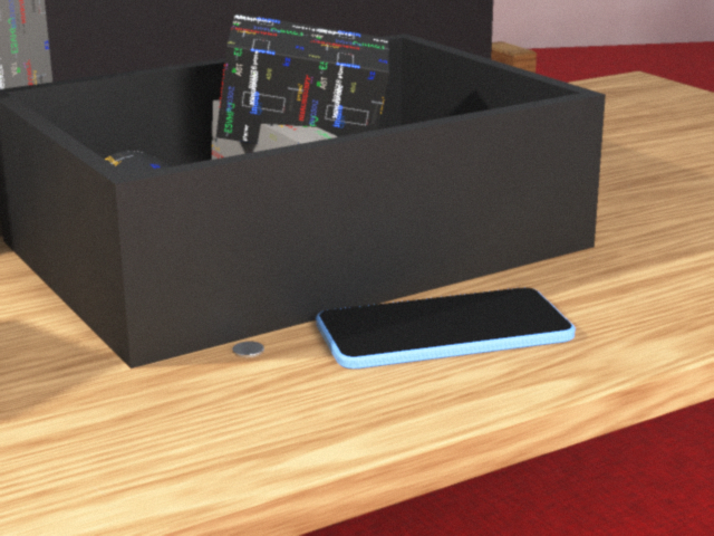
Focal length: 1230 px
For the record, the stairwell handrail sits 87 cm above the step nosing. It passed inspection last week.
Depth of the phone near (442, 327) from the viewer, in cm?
79
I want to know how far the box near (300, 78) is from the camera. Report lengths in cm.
91
